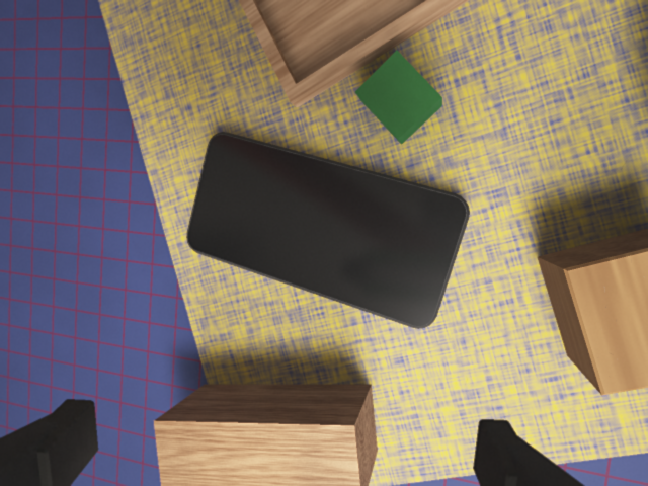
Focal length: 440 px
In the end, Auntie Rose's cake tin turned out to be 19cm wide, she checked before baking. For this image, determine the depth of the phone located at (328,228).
25.4cm
